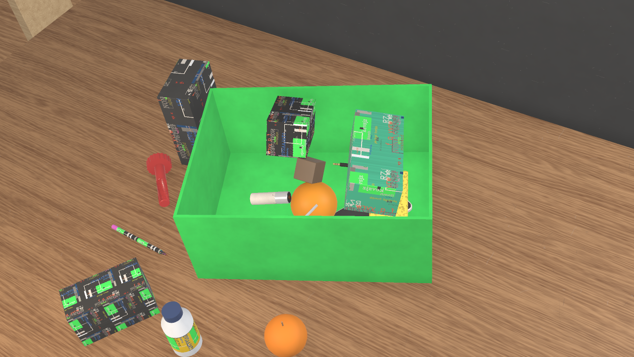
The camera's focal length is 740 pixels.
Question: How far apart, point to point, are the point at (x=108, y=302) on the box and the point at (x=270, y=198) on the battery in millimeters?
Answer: 317 millimeters.

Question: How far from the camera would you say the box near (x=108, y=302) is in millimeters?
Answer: 1162 millimeters.

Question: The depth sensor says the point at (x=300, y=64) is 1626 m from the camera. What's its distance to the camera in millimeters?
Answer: About 1626 millimeters, going by the photo. Is 1626 m a typo?

